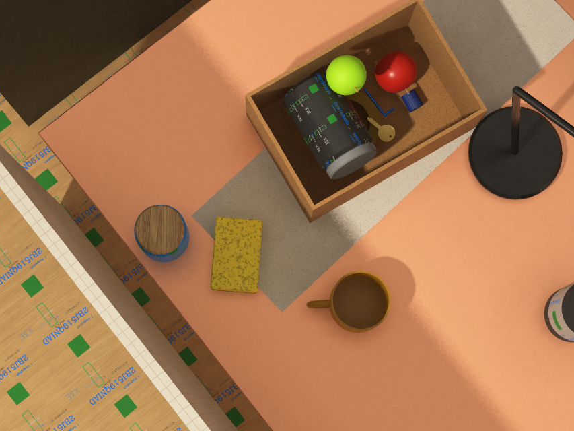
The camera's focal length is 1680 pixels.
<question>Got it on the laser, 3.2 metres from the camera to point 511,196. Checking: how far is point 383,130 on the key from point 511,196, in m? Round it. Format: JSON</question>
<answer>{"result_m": 0.3}</answer>
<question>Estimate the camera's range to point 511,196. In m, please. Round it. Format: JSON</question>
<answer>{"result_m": 3.2}</answer>
